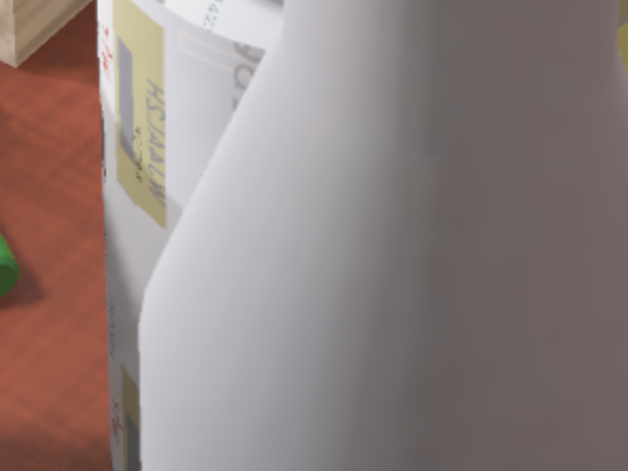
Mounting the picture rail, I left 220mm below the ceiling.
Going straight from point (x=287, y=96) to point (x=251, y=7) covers 79mm.
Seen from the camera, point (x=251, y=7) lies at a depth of 381mm.
